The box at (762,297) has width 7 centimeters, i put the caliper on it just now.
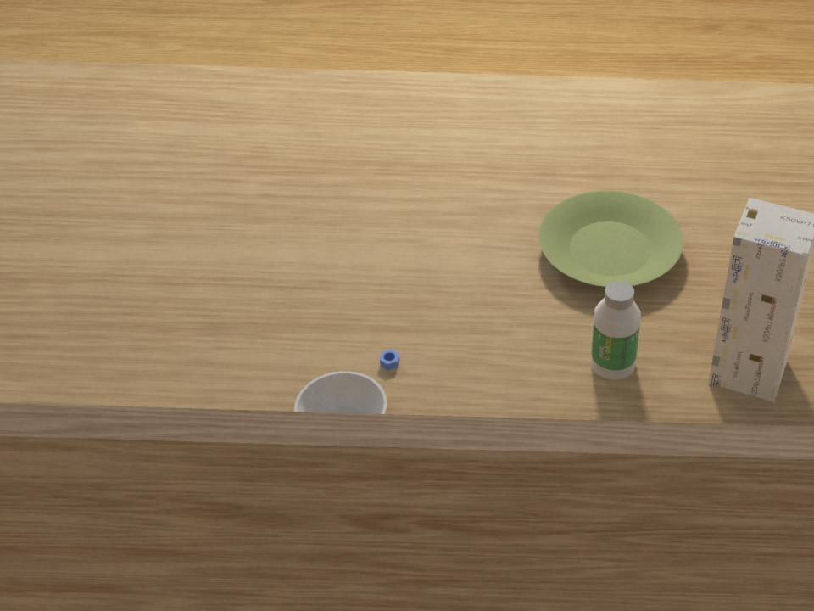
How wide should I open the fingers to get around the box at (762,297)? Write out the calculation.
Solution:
Physical span: about 7.0 cm (given)
There's nothing to calculate: the width is 7.0 cm.
